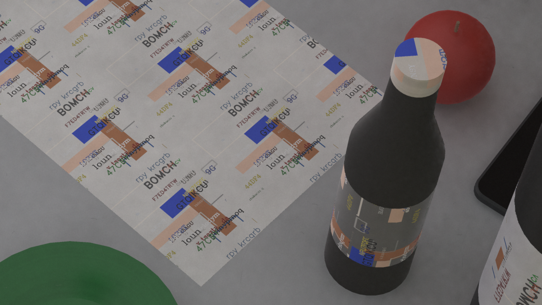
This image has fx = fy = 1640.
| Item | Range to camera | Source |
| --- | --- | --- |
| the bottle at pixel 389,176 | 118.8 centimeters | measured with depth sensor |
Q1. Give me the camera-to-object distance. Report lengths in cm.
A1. 118.8 cm.

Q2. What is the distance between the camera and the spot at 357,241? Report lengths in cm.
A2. 126.9 cm.

